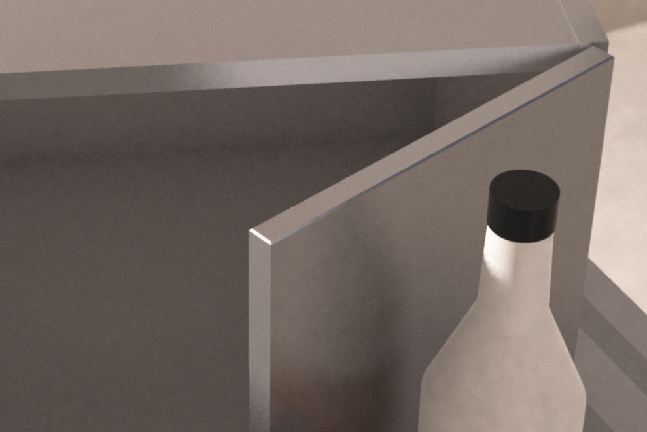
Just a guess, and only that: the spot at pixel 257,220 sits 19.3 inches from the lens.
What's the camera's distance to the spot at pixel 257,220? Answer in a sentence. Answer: It's 49.2 inches away.
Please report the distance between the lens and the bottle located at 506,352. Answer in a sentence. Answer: I'd say 32.4 inches.
